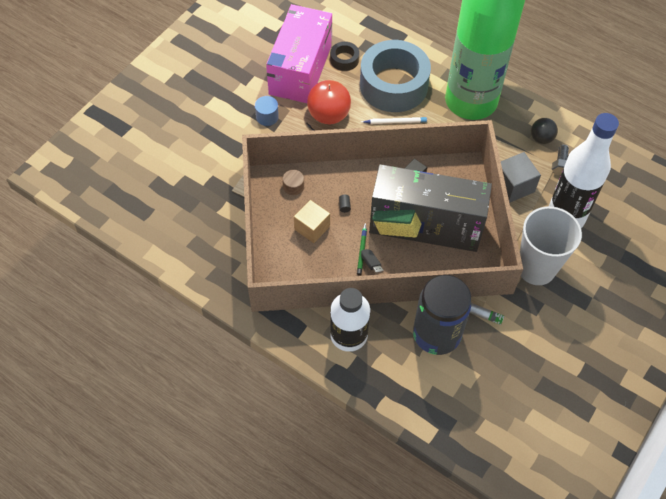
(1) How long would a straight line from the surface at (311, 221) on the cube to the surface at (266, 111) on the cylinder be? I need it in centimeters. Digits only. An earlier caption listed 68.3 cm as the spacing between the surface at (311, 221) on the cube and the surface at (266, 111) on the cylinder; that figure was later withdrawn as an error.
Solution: 22.7
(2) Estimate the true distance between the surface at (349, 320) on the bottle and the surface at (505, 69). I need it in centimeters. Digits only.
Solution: 48.8
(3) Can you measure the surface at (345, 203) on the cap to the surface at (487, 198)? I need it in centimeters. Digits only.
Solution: 21.9
